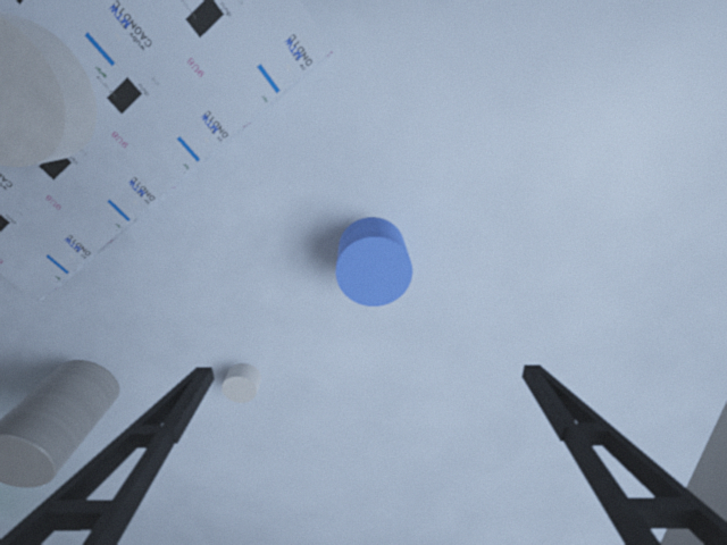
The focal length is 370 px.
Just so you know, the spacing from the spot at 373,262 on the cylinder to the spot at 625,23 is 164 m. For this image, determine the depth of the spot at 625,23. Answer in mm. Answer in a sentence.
That's 173 mm.
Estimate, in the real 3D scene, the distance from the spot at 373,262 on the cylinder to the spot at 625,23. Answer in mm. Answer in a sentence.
That 164 m doesn't fit this picture. I'd estimate 164 mm.
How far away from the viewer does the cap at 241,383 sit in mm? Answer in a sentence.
The depth is 244 mm.
